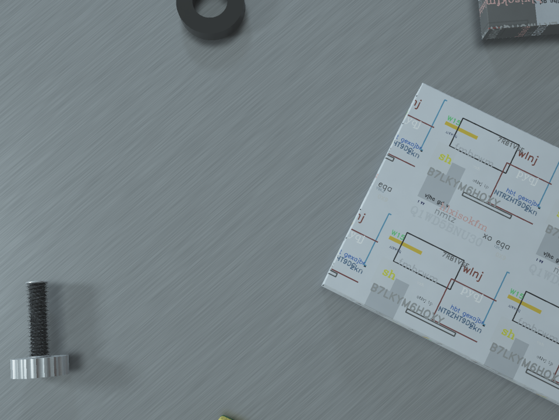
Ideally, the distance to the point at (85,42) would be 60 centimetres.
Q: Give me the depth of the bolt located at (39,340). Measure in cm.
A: about 71.5 centimeters
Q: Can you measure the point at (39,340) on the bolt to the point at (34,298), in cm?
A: about 3.6 centimeters
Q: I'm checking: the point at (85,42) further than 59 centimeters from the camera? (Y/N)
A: Y
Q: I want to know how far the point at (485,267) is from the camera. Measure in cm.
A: about 69.5 centimeters
